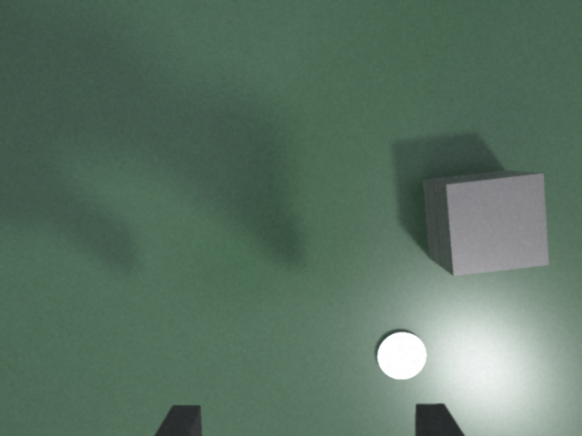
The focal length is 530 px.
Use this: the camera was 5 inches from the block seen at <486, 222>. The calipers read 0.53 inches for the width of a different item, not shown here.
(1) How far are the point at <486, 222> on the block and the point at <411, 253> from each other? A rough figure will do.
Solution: About 1 inch
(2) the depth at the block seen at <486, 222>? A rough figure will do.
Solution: 5 inches
